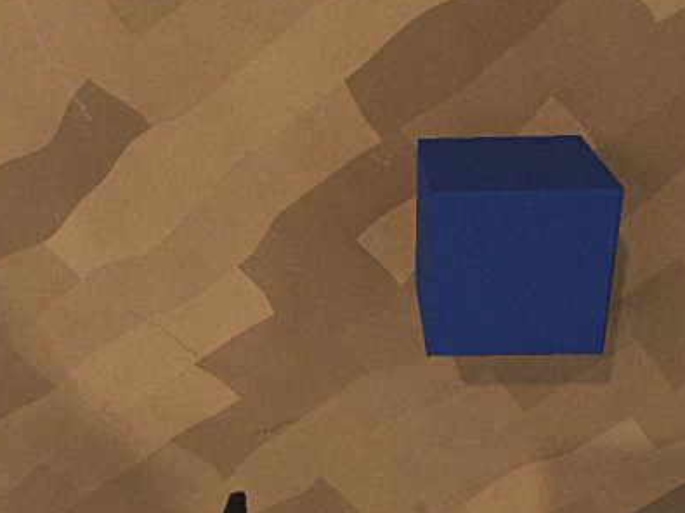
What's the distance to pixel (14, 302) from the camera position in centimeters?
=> 19.9
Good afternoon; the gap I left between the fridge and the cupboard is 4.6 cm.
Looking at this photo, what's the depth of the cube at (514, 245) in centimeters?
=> 15.5
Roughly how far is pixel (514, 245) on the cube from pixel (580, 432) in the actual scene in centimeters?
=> 7.8
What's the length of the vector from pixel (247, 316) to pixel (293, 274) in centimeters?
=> 1.5
